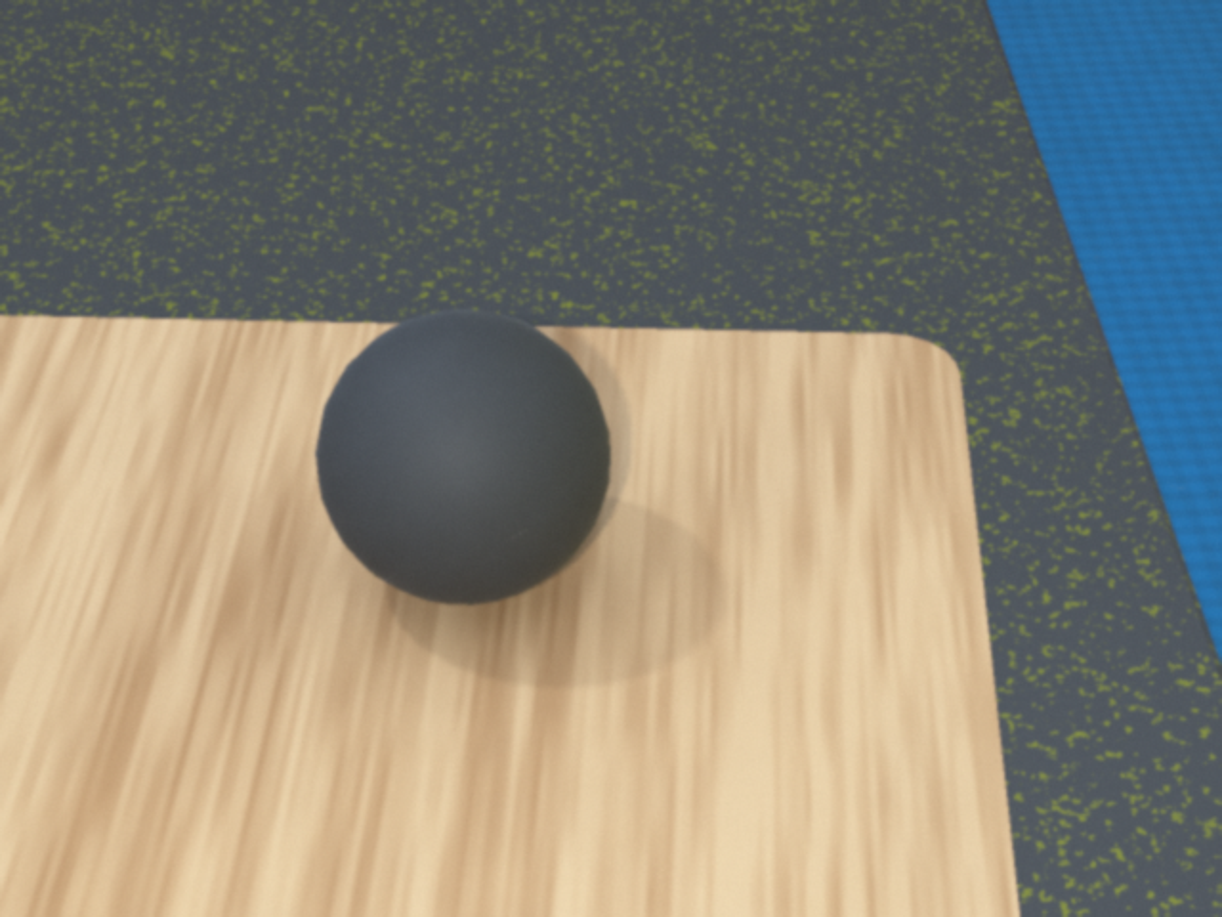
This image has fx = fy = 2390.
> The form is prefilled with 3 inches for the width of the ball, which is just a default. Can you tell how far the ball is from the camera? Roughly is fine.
About 17 inches
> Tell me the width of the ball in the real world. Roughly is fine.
About 2 inches
